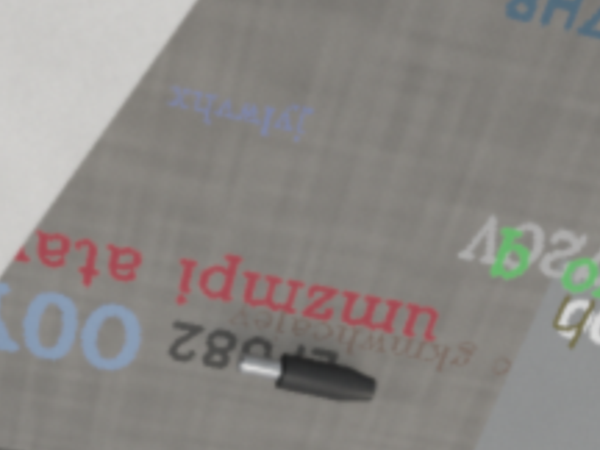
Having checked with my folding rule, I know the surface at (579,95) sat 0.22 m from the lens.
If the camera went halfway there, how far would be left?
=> It works out to 0.11 m.
